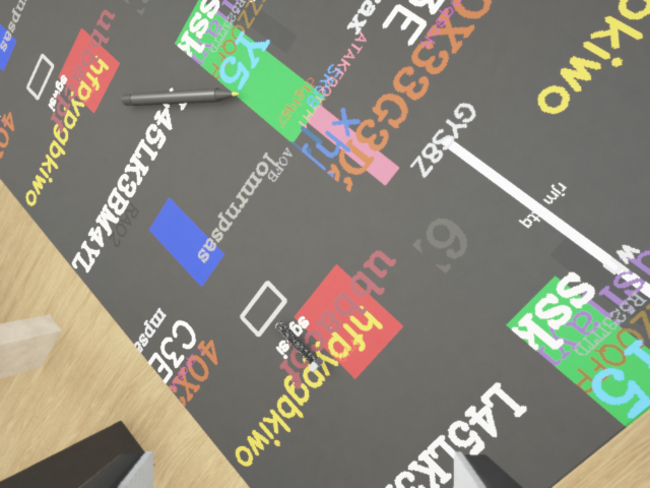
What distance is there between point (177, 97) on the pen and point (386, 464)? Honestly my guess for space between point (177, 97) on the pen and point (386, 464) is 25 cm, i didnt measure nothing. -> 27 cm
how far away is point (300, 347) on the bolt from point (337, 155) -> 12 cm
